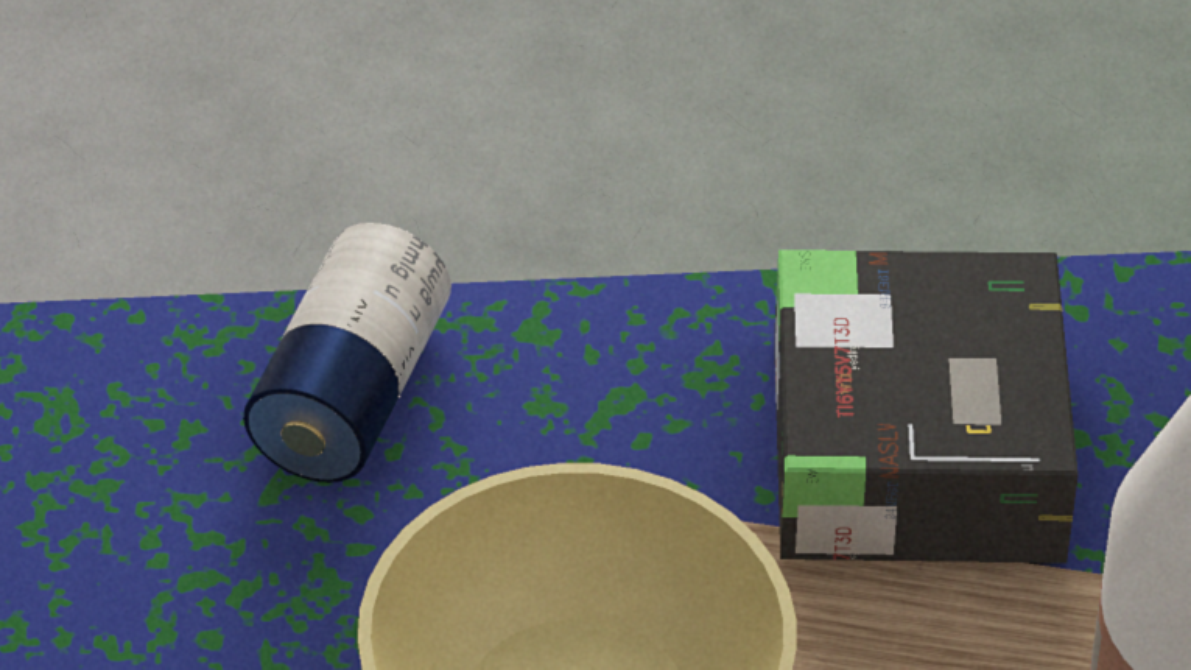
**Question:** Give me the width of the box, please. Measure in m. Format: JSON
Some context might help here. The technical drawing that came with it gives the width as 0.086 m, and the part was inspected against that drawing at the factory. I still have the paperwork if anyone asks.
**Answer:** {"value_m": 0.086}

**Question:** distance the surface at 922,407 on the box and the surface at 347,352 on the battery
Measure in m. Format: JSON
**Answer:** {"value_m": 0.172}

